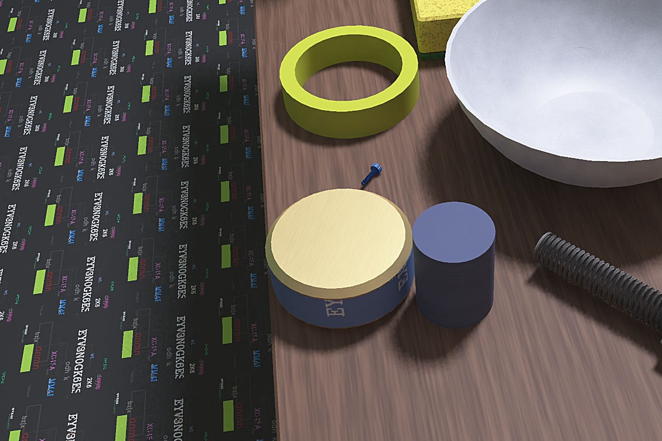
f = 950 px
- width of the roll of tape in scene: 9.5 centimeters
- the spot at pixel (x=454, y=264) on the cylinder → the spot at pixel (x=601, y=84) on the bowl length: 23.7 centimeters
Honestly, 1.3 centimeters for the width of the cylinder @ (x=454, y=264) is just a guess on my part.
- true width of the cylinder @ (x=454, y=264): 4.3 centimeters
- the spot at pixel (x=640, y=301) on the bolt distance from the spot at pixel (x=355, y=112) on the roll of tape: 23.1 centimeters
